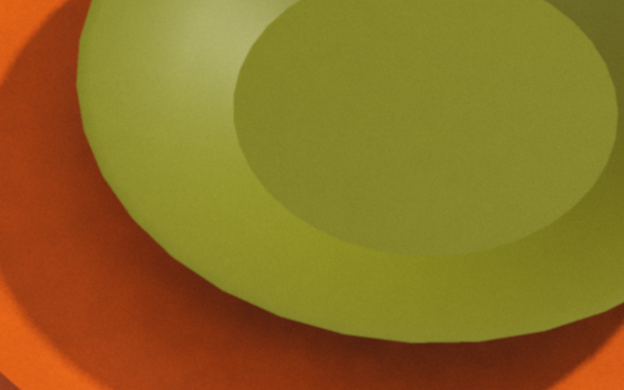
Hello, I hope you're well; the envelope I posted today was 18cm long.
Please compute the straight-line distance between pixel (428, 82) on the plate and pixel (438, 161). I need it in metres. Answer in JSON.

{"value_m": 0.024}

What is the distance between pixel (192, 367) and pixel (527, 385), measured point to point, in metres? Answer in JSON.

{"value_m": 0.071}

